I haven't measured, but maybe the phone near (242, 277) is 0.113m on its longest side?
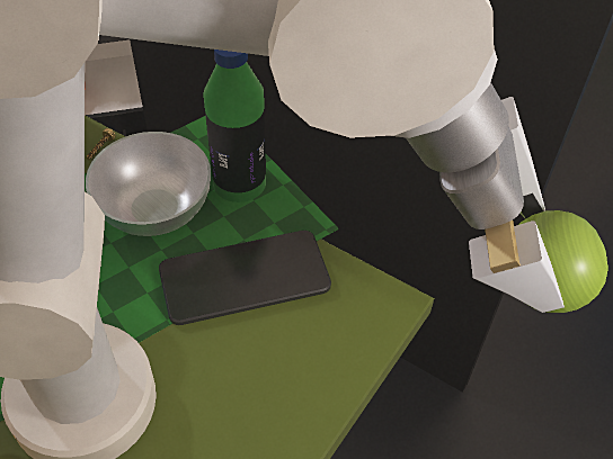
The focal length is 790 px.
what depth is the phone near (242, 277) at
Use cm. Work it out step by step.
Real span: about 15.7 cm
Endpoints: (163, 294), (322, 260)
Apparent span = sqrt((322 - 163)^2 + (294 - 260)^2) = 163 px
Depth = focal length * real span / apparent span = 790 * 15.7 / 163 = 76.1 cm
